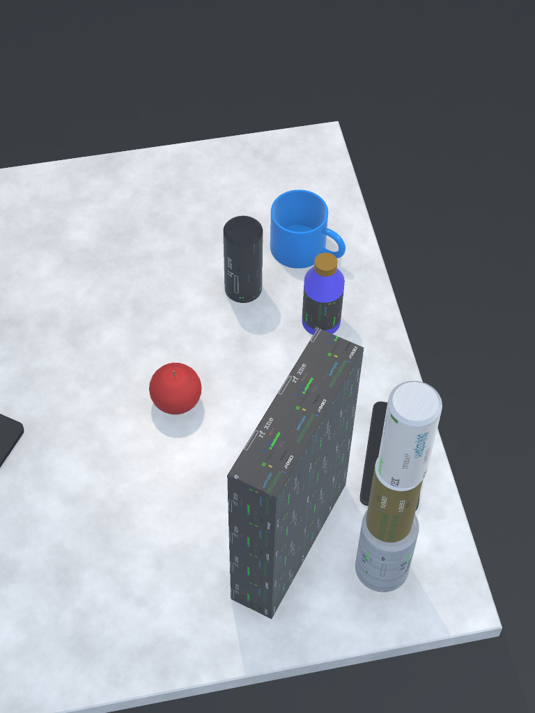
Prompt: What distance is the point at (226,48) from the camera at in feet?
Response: Roughly 9.9 feet.

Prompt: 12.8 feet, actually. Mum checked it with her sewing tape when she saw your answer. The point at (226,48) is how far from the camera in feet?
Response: The camera is 12.8 feet from the point at (226,48).

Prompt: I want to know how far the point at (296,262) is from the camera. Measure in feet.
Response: The depth is 7.7 feet.

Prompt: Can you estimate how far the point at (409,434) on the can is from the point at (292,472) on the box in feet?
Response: Straight line: 0.5 feet.

